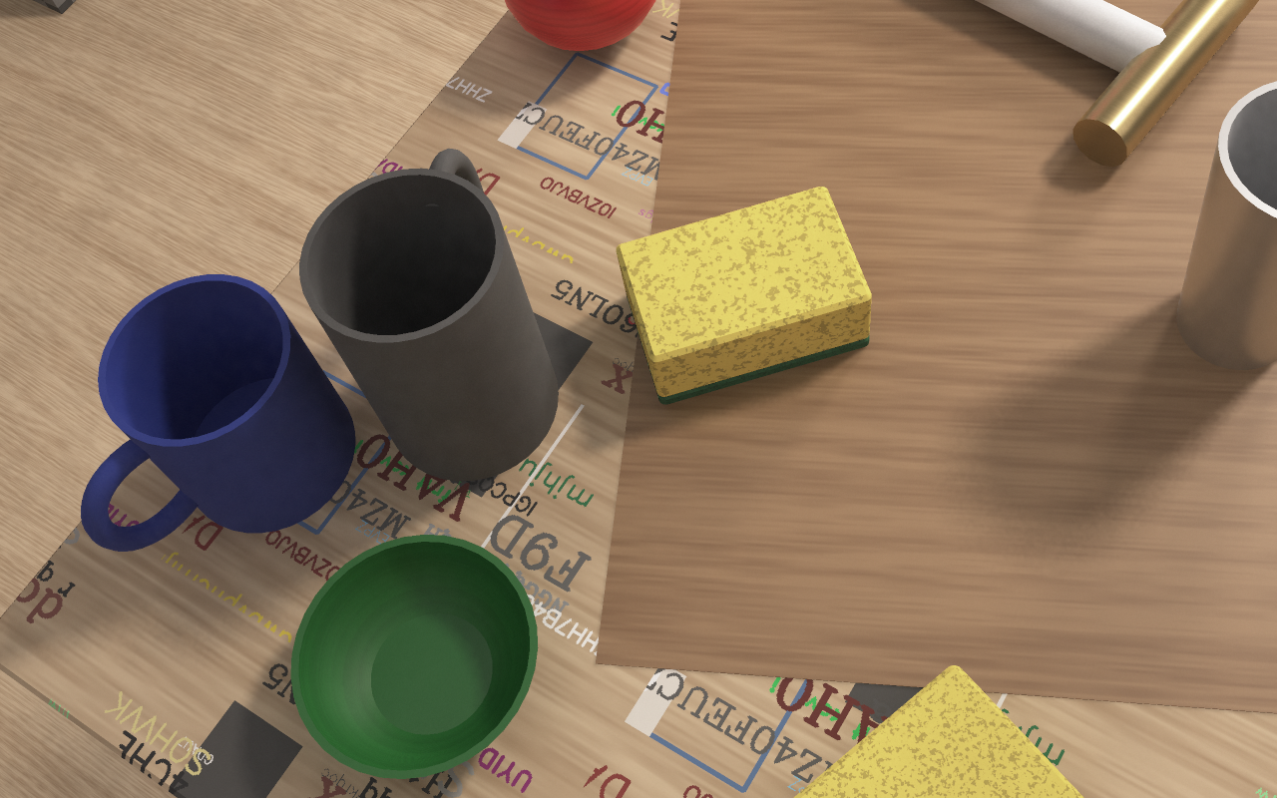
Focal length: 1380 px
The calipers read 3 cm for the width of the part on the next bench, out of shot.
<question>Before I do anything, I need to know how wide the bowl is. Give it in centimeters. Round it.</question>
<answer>Probably around 9 cm.</answer>
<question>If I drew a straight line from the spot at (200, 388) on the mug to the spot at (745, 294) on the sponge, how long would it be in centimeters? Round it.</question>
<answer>I get 24 cm.</answer>
